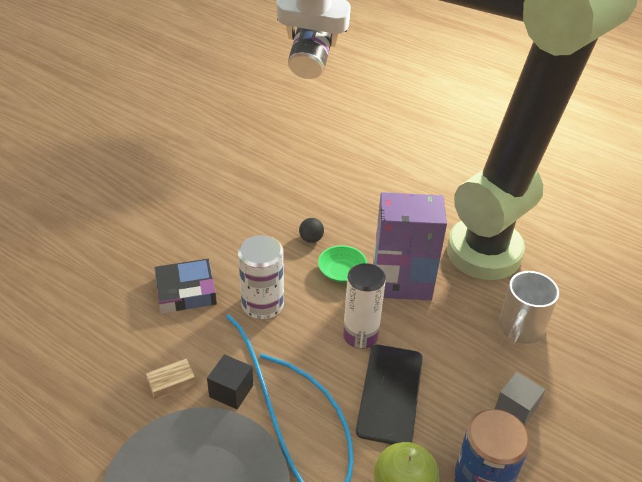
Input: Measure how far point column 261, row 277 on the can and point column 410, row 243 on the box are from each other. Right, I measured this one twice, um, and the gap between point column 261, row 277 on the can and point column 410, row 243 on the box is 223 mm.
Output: 223 mm
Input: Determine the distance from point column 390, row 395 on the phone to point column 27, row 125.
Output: 937 mm
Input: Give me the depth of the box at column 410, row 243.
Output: 1075 mm
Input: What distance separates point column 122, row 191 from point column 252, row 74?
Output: 463 mm
